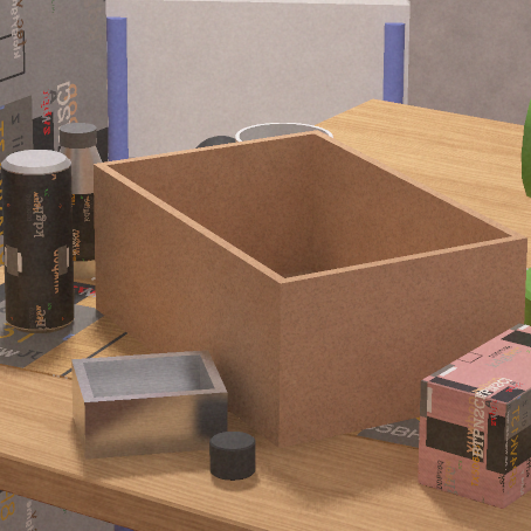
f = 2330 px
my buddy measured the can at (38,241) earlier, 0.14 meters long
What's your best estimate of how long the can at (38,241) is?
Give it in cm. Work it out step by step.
Physical span ≈ 14.0 cm, as given
So the length is 14.0 cm.
